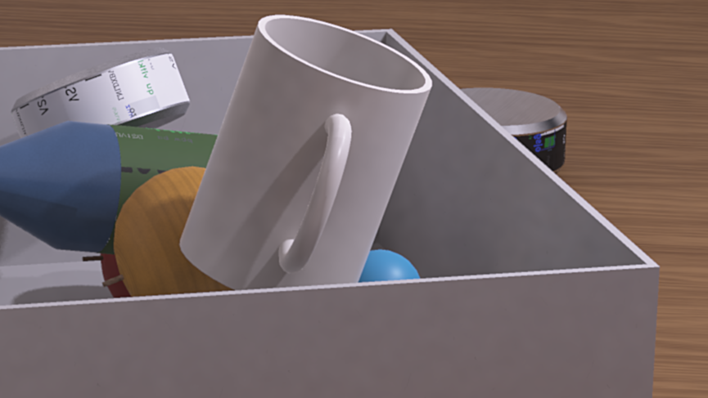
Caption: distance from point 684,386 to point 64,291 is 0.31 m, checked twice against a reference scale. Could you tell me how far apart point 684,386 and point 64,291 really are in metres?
0.31 m
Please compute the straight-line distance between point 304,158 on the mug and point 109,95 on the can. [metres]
0.21 m
